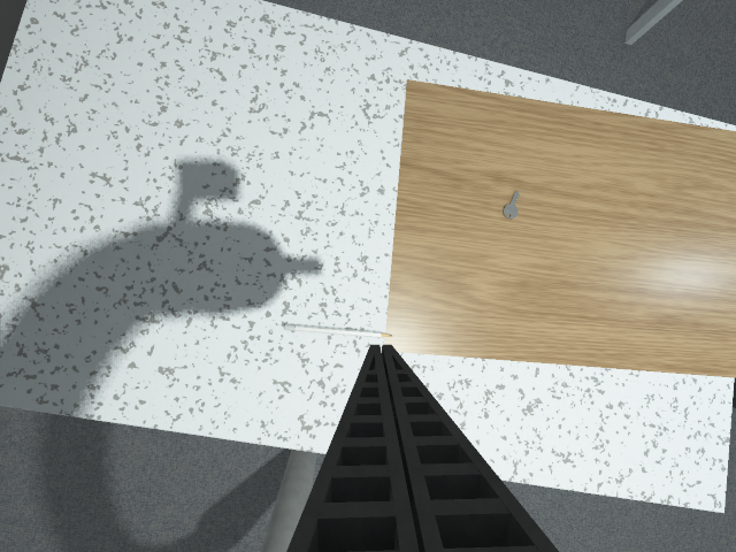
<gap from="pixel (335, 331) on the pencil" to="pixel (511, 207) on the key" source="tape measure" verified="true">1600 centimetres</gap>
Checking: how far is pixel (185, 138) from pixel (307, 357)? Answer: It's about 31.3 centimetres.
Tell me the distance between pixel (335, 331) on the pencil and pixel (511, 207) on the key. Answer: About 28.8 centimetres, going by the photo. Is 1600 centimetres a typo?
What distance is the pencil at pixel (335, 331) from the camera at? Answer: The depth is 38.1 centimetres.
